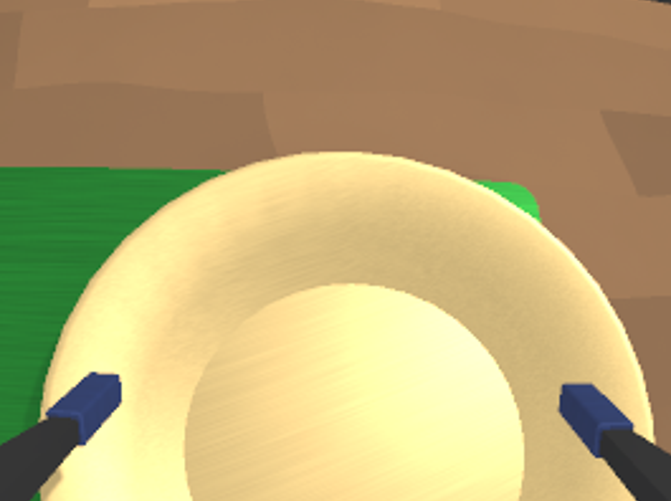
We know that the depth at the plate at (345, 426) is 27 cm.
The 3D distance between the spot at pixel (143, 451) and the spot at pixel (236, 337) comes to 6.1 cm.
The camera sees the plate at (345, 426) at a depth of 27 cm.
